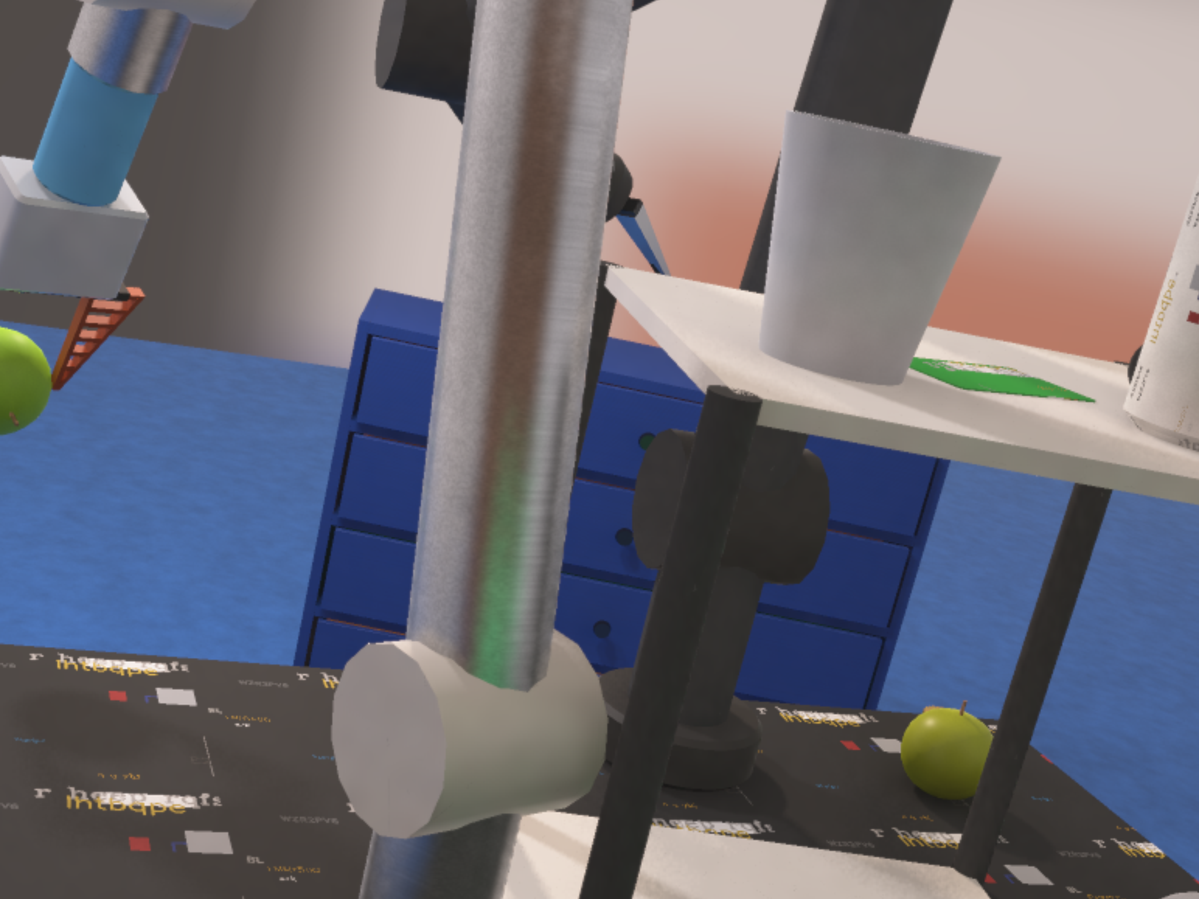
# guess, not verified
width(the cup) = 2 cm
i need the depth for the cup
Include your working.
Real size ≈ 7.1 cm
Endpoints: (772, 233), (949, 273)
Size in pixels = sqrt((949 - 772)^2 + (273 - 233)^2) = 181 px
Focal length ≈ 1620 px
Distance = focal length * real size / size in pixels = 1620 * 7.1 / 181 = 63.5 cm
